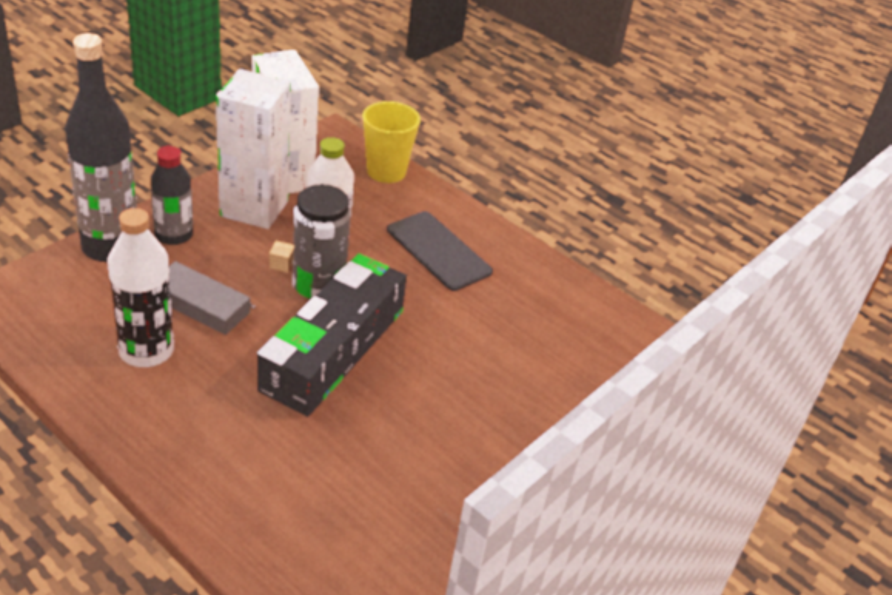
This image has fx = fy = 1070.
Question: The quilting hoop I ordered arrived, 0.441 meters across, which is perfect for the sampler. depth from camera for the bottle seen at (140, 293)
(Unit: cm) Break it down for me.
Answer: Physical span ≈ 6.2 cm
Edge pixels: (112, 290), (169, 284)
Span in pixels = √((169 - 112)² + (290 - 284)²) = 57 px
Distance = focal length · physical span / span in pixels = 1070 · 6.2 / 57 = 116.4 cm
